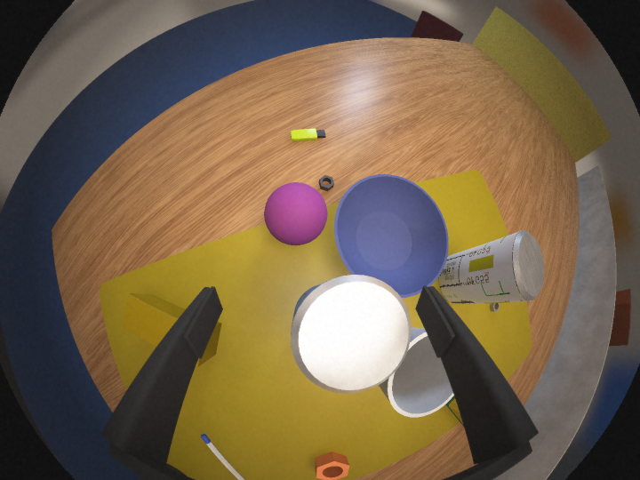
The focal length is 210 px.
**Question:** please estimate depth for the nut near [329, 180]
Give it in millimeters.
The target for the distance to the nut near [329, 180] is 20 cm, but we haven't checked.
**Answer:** ~249 millimetres

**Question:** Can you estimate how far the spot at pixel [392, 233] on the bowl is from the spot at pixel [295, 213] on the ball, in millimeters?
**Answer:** ~125 millimetres

